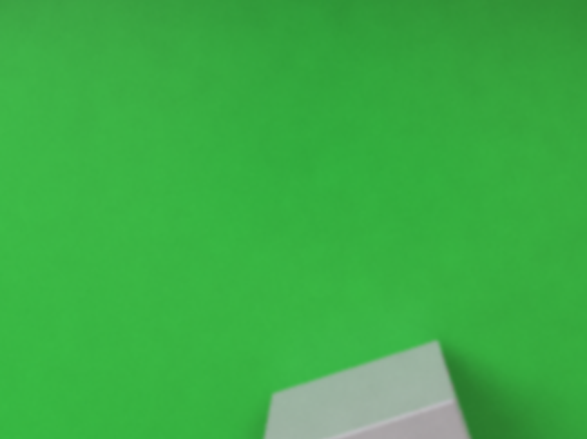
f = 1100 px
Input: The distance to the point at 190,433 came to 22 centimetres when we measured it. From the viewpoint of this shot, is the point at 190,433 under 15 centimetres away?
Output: No
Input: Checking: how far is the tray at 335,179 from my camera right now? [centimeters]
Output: 21
